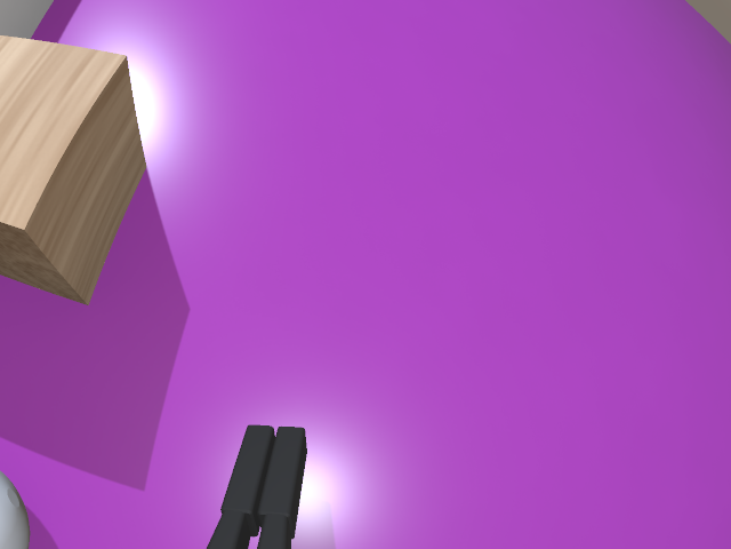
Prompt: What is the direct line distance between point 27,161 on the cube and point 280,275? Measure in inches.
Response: Somewhere around 3.3 in.

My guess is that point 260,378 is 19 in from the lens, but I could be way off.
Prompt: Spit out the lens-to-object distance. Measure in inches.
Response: It's roughly 5.1 in from the lens.

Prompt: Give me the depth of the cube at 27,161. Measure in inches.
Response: That's 3.1 in.

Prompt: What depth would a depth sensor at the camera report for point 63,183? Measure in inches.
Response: Somewhere near 3.4 in.

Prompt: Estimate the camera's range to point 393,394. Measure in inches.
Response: Its depth is about 5.5 in.

